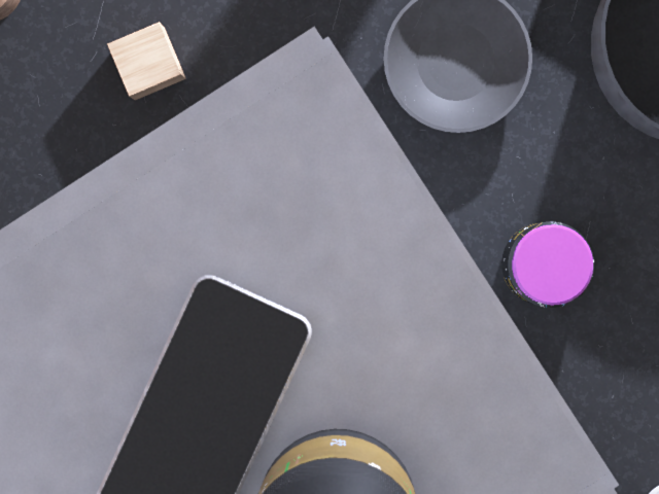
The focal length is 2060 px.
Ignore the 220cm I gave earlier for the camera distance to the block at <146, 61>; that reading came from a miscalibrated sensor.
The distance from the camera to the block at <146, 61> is 166.1cm.
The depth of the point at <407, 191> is 114.4cm.
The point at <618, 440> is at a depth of 170.2cm.
